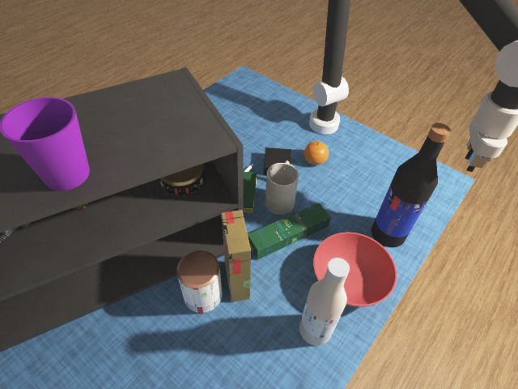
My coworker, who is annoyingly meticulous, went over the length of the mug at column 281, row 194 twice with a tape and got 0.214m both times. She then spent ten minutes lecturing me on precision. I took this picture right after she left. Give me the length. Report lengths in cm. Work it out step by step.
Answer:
Physical size ≈ 21.4 cm (as stated)
There's nothing to calculate: the length is 21.4 cm.
